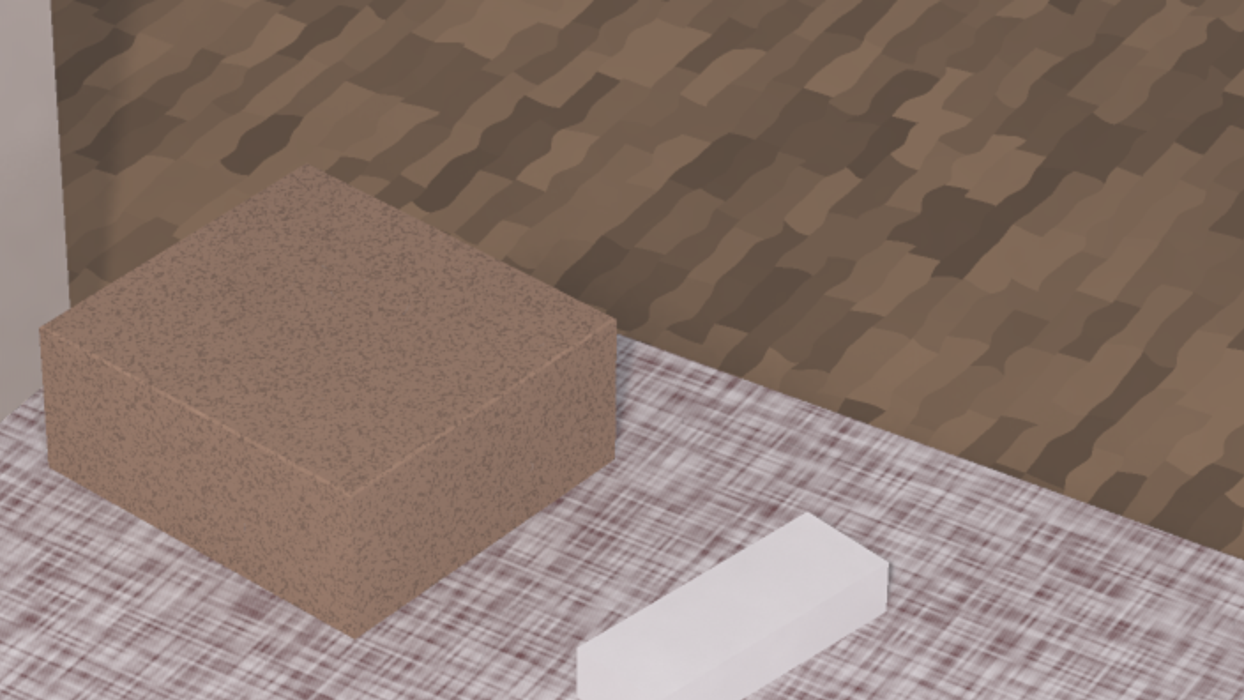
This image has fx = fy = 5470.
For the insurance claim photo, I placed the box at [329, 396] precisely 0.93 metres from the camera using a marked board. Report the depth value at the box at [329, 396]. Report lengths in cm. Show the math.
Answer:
Distance ~ 93.0 cm, as given
Answer: 93.0 cm
